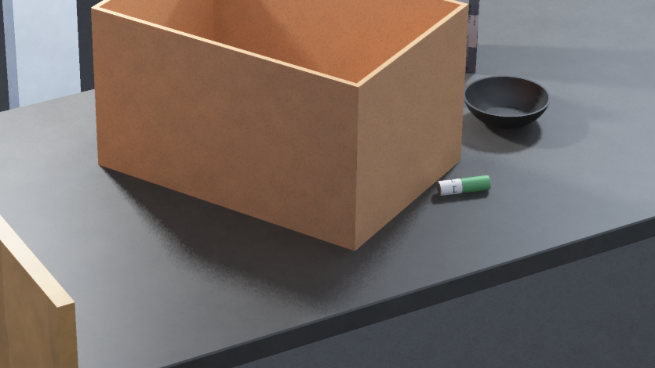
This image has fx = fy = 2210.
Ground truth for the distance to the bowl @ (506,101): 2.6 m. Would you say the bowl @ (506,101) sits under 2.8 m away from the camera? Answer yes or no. yes
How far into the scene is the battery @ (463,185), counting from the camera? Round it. 2.4 m
